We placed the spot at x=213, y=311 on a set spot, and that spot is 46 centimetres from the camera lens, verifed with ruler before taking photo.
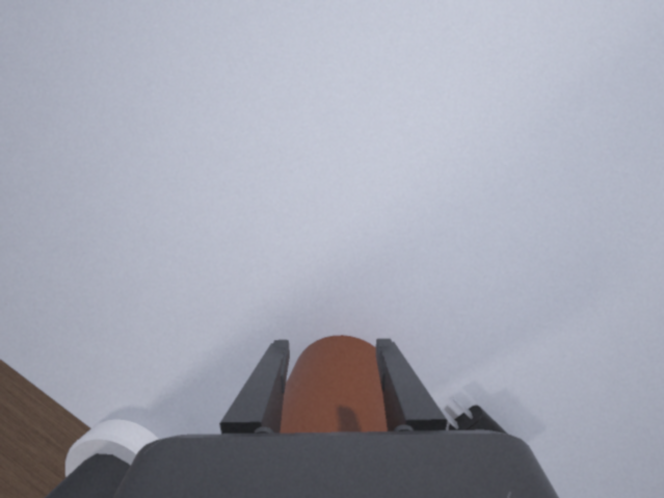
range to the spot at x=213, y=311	46 centimetres
